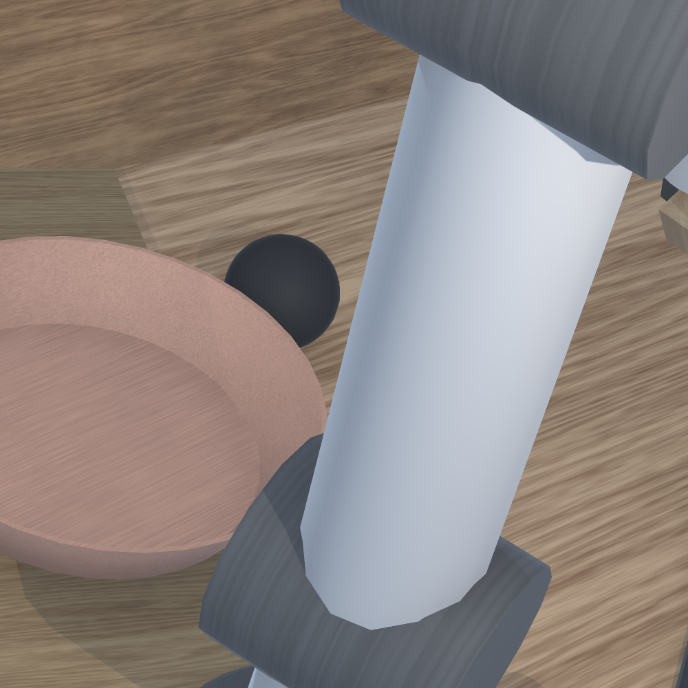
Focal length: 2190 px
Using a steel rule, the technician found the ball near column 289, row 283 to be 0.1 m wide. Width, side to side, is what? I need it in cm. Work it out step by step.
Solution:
Real size = 10.0 cm (your figure)
There's nothing to calculate: the width is 10.0 cm.
